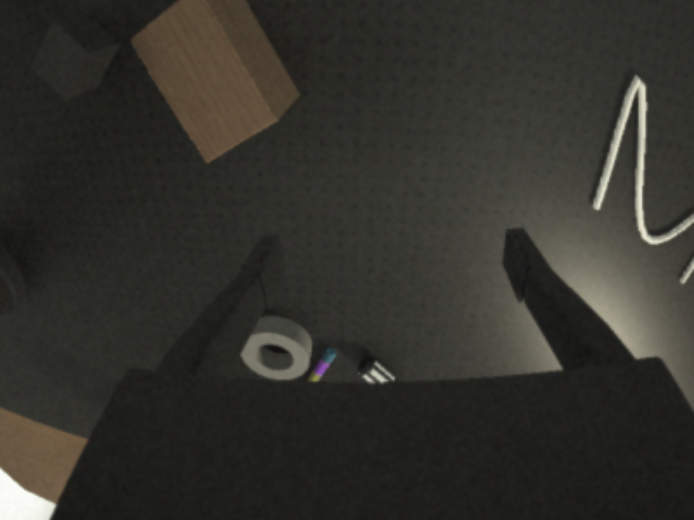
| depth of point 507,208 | 10 inches. |
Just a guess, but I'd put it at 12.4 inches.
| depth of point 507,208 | 10 inches. |
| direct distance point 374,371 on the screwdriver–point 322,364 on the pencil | 1.7 inches. |
